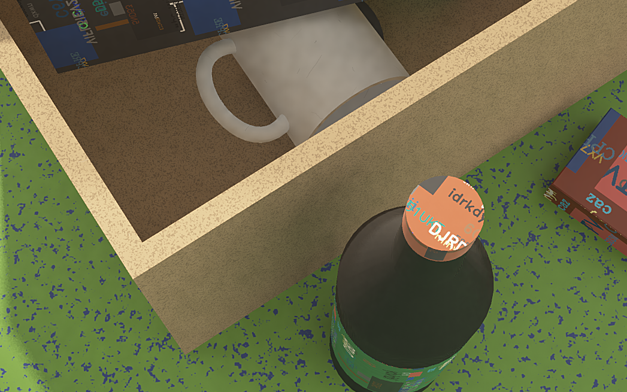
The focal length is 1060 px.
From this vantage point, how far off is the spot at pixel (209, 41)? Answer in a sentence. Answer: It's 0.756 meters away.
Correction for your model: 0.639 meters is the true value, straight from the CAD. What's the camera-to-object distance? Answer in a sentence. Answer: That's 0.639 meters.
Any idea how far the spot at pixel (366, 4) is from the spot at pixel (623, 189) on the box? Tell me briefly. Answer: Straight line: 0.181 meters.
